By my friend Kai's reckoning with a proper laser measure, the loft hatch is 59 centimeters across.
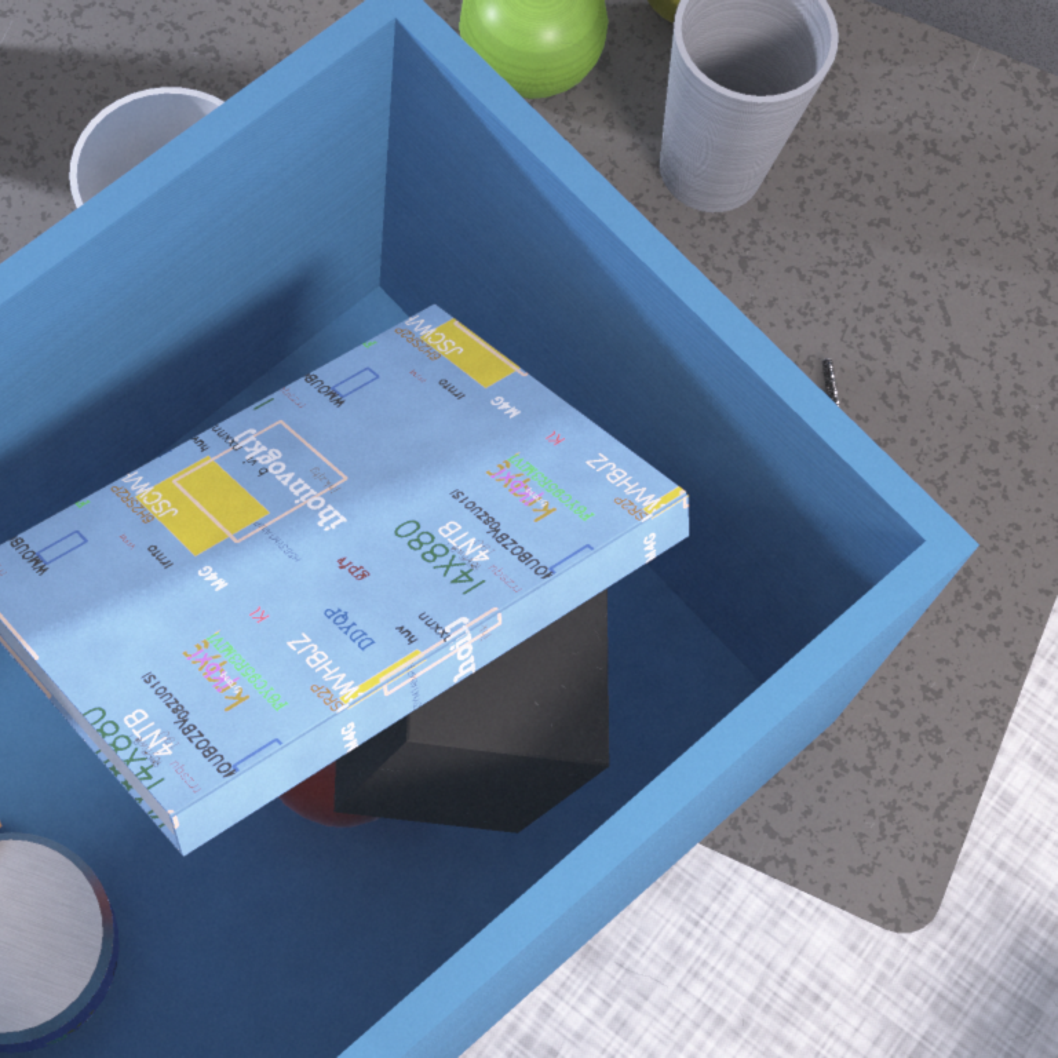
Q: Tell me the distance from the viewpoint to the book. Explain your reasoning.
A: True size ≈ 21.6 cm
Endpoints: (64, 716), (563, 400)
Size in pixels = √((563 - 64)² + (716 - 400)²) = 591 px
Focal length ≈ 2150 px
Distance = focal length · true size / size in pixels = 2150 · 21.6 / 591 = 78.6 cm
